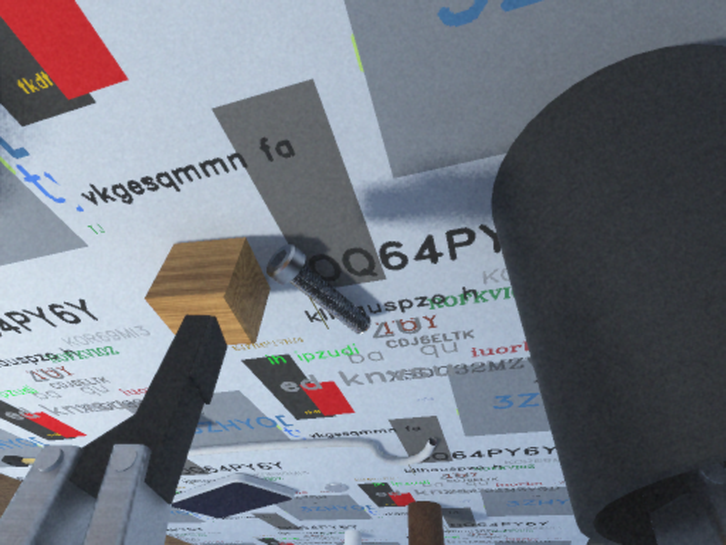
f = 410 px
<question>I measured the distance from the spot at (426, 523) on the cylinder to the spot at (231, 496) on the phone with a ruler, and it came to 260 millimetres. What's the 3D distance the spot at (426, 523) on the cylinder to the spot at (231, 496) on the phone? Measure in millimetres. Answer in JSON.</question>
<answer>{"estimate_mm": 260}</answer>
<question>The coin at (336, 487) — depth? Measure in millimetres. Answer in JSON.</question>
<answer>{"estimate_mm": 519}</answer>
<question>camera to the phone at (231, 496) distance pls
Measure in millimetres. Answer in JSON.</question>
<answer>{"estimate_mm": 540}</answer>
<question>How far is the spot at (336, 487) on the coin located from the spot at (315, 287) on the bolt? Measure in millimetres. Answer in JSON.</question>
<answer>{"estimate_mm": 400}</answer>
